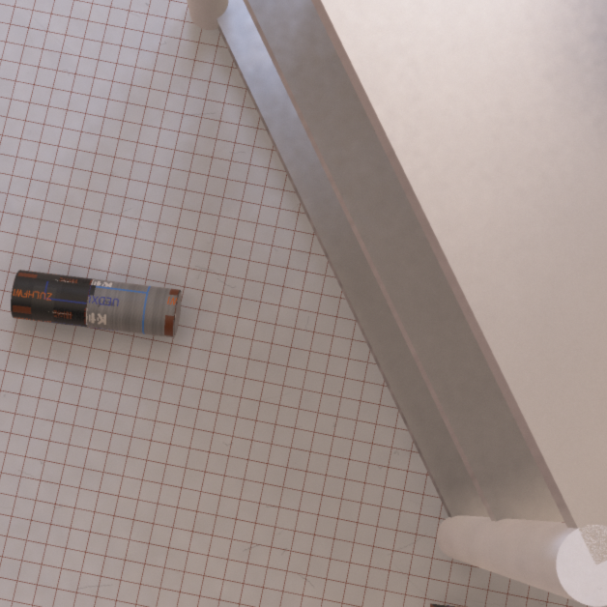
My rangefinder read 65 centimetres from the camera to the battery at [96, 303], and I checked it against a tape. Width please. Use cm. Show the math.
Depth = 65.0 cm, as given
Edge pixels: (92, 327), (98, 279)
Size in pixels = √((98 - 92)² + (327 - 279)²) = 48 px
Focal length ≈ 1380 px
True size = depth · size in pixels / focal length = 65.0 · 48 / 1380 = 2.3 cm
